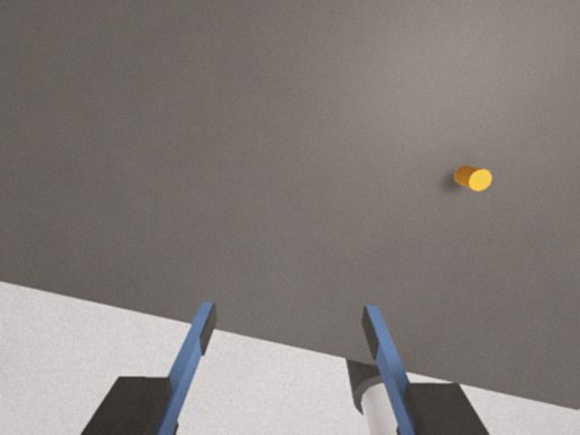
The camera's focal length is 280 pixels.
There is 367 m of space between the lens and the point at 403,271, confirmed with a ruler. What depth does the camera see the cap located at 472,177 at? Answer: The depth is 295 millimetres.
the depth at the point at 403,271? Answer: Roughly 367 millimetres. The 367 m figure must have the wrong number or unit.
